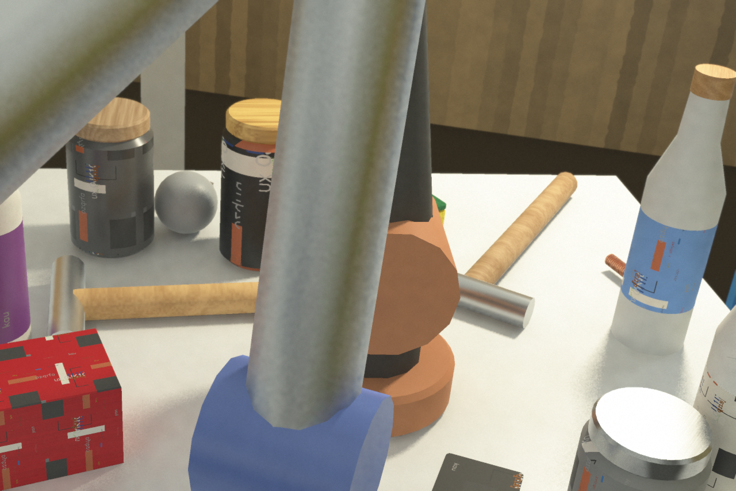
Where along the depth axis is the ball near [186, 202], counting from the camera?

around 916mm

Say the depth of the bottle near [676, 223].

around 789mm

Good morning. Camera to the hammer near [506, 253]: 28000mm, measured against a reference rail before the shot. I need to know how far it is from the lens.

Roughly 926mm. The 28000mm figure must have the wrong number or unit.

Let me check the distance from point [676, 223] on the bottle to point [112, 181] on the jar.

around 451mm

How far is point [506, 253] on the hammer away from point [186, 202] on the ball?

around 287mm

